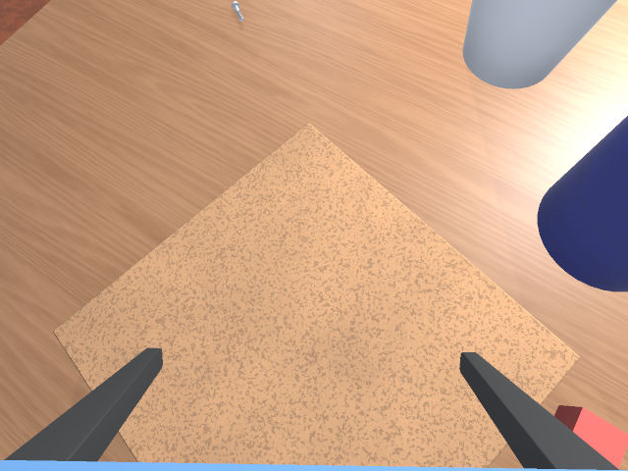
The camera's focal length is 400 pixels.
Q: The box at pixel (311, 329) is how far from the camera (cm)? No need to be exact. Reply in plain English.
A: Along the camera's viewing axis, the box at pixel (311, 329) is 18 cm out.
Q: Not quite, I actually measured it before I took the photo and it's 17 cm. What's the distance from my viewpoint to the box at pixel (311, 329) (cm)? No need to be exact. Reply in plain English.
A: Along the camera's viewing axis, the box at pixel (311, 329) is 17 cm out.
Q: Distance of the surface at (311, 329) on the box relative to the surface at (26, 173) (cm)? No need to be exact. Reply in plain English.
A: The straight-line distance between the surface at (311, 329) on the box and the surface at (26, 173) is 20 cm.
